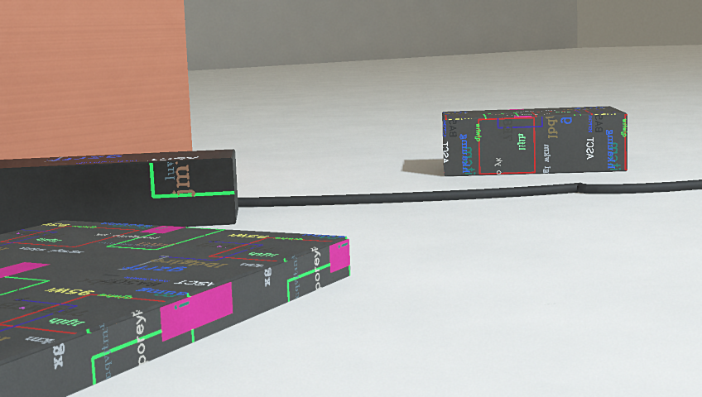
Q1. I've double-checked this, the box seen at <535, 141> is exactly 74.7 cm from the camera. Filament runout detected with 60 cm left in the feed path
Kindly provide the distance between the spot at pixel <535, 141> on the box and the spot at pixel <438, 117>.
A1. Going straight from the spot at pixel <535, 141> on the box to the spot at pixel <438, 117> covers 54.6 cm.

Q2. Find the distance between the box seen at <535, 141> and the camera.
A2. The box seen at <535, 141> has a depth from the camera of 74.7 cm.

